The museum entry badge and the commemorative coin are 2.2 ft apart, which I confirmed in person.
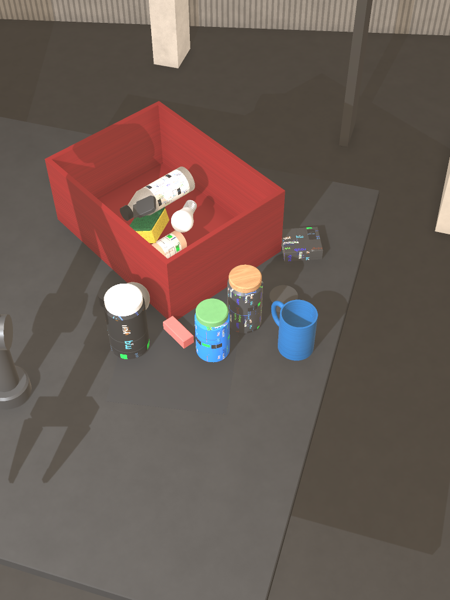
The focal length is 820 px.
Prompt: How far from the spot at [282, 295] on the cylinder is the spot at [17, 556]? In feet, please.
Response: 2.3

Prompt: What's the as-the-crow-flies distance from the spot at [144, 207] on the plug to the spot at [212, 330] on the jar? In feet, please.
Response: 1.1

